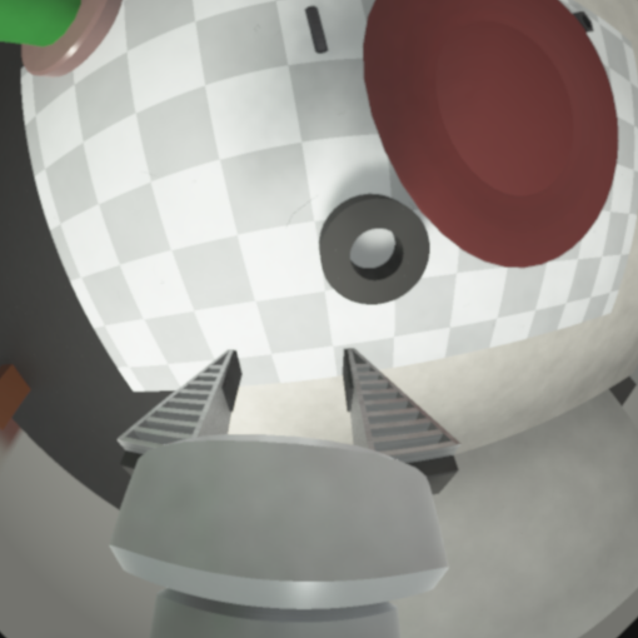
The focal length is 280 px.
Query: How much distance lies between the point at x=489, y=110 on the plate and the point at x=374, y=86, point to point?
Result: about 8.3 cm
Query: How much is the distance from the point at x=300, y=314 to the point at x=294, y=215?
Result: about 7 cm
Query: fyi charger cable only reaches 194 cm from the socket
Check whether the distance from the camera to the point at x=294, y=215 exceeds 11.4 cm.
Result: yes
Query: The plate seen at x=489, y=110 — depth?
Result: about 11.6 cm
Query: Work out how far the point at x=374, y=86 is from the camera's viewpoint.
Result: about 10.1 cm
